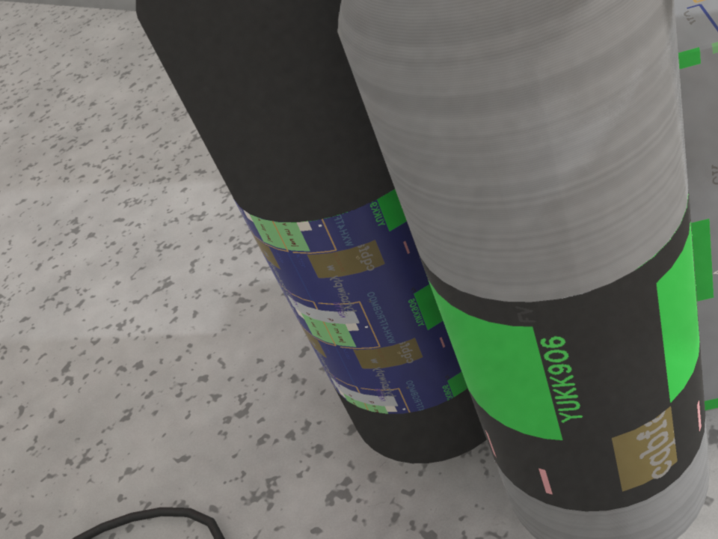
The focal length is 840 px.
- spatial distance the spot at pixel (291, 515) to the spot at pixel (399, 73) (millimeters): 264
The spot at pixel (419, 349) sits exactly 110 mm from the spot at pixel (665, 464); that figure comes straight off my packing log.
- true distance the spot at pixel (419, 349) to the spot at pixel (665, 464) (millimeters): 110
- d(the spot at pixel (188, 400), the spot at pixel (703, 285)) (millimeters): 303
